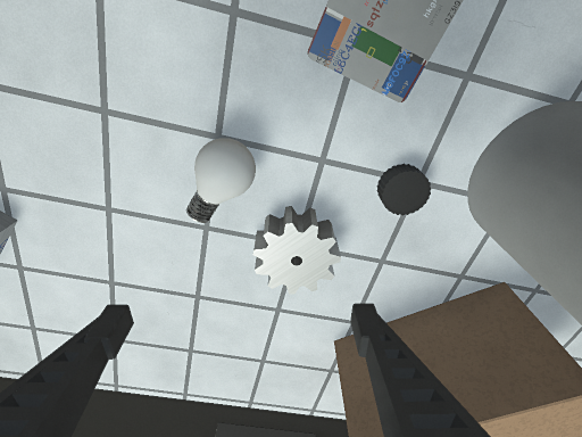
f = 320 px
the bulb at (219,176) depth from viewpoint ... 14.8 centimetres
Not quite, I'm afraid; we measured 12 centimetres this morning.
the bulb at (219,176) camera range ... 12 centimetres
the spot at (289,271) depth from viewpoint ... 15.2 centimetres
